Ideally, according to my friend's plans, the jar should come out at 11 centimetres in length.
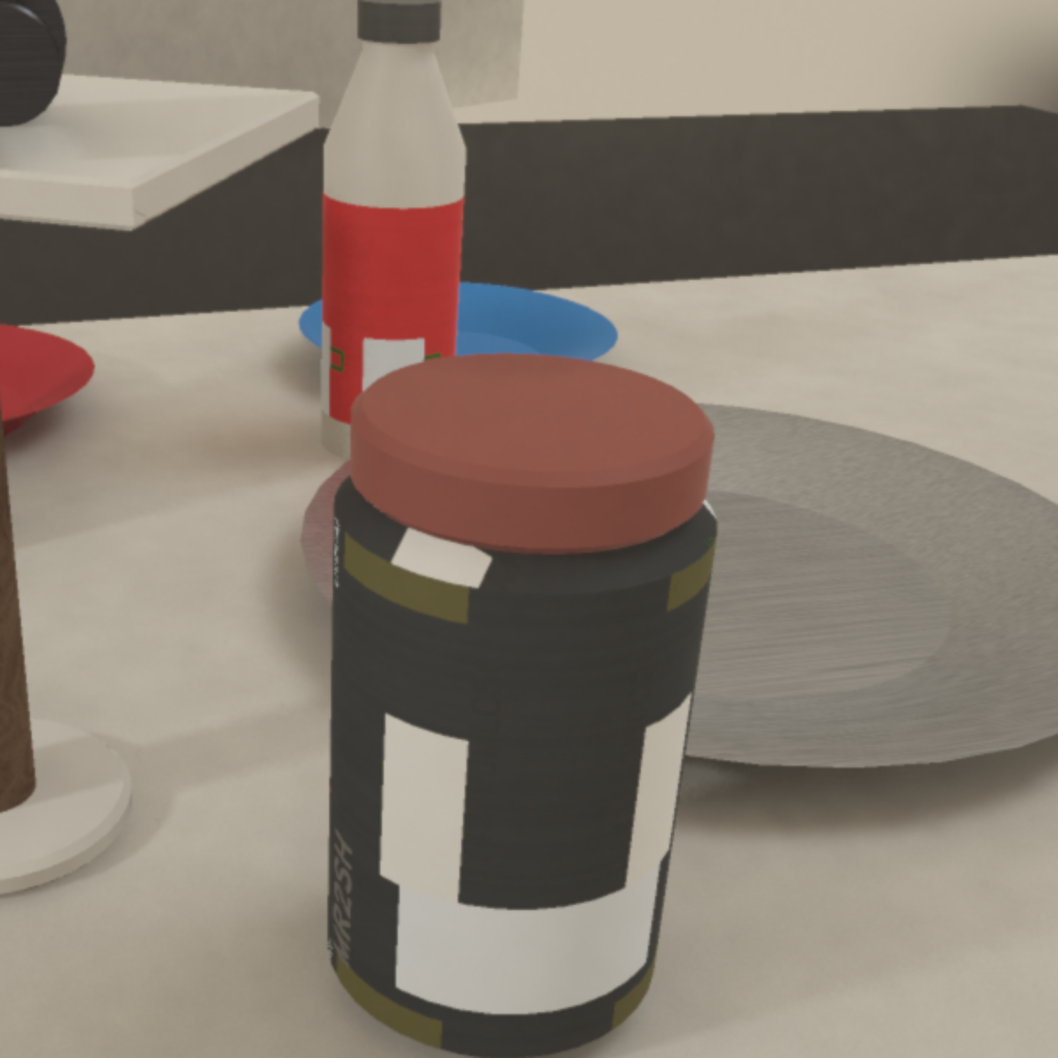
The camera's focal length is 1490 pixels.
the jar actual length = 13.8 centimetres
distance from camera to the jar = 25.8 centimetres
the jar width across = 6.7 centimetres
